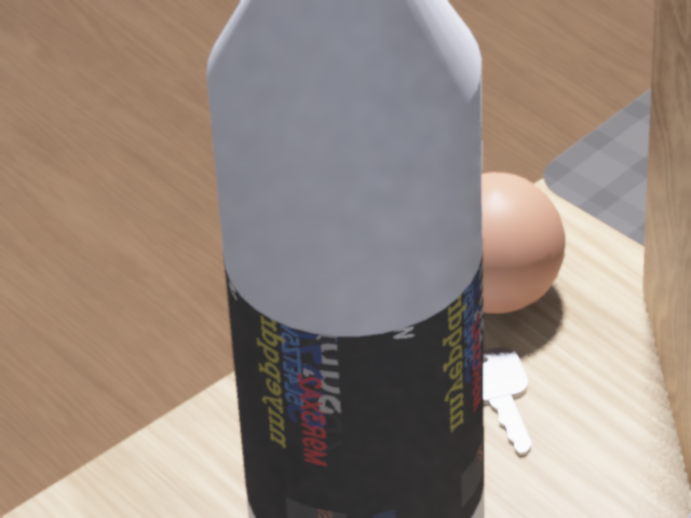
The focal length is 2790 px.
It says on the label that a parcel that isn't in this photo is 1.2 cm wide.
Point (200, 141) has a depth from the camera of 231.6 cm.
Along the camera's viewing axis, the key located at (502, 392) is 110.4 cm out.
